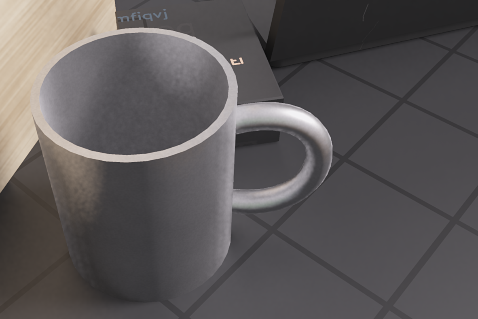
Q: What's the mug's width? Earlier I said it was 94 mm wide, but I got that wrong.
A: about 85 mm
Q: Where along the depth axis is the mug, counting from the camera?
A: about 204 mm
